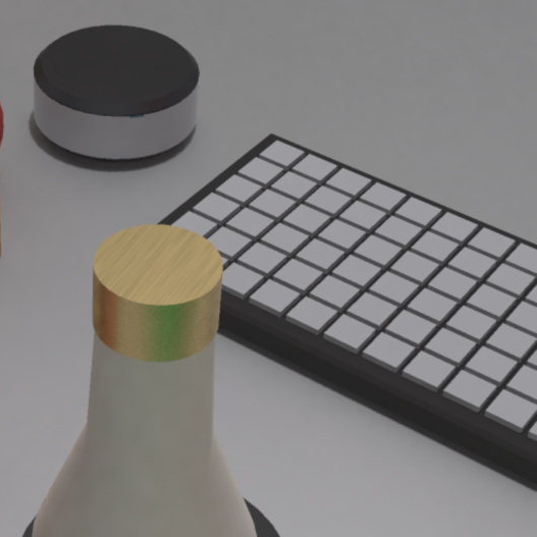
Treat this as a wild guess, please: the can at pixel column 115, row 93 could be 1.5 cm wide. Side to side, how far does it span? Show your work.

Distance ~ 80.5 cm
Opposite edges: (34, 93), (198, 93)
Apparent span = 198 - 34 = 164 px
Focal length ~ 1600 px
Actual span = distance * apparent span / focal length = 80.5 * 164 / 1600 = 8.3 cm
